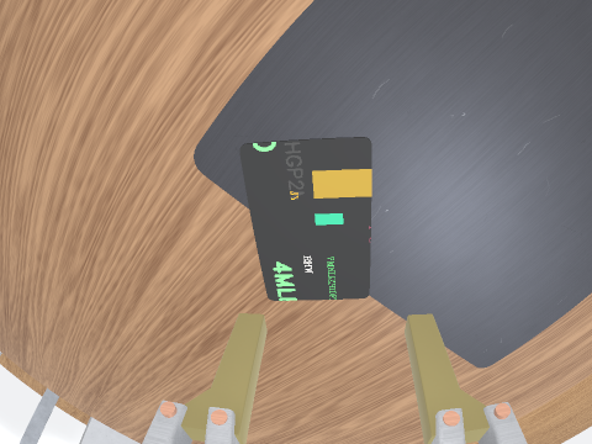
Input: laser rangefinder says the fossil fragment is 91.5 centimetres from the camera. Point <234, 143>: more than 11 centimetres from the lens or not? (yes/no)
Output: yes
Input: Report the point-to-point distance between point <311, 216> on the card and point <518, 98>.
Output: 10.4 centimetres
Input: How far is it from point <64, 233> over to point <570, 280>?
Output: 31.1 centimetres
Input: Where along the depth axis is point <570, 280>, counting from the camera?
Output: 15.5 centimetres
